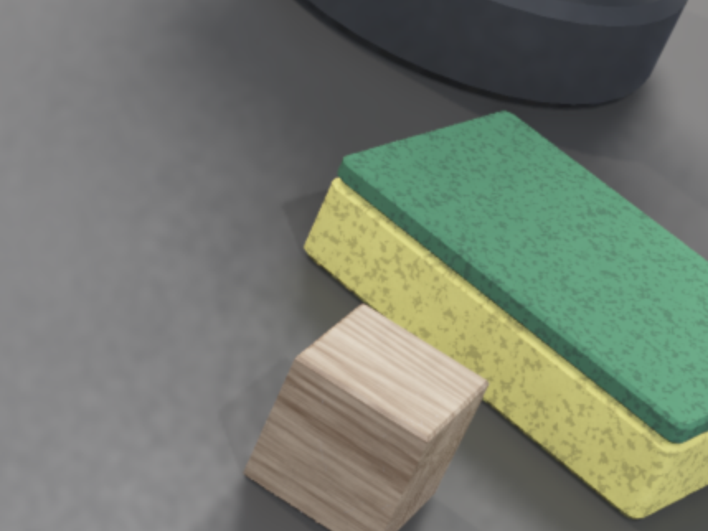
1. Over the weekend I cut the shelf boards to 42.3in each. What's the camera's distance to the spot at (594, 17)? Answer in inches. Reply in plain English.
Roughly 31.7in.
